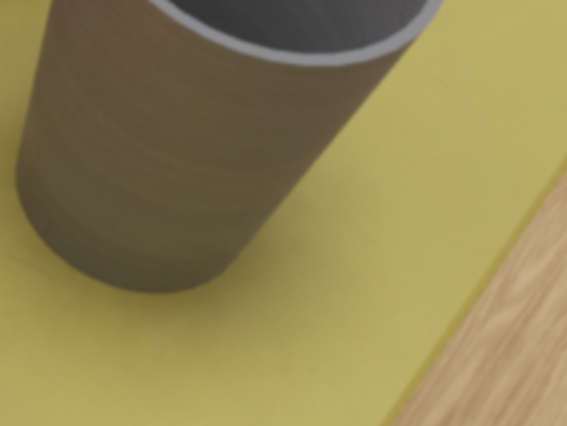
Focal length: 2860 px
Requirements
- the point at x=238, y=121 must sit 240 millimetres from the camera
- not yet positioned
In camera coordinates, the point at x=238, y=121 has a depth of 614 millimetres.
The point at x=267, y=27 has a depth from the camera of 685 millimetres.
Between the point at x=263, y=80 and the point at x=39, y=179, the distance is 87 millimetres.
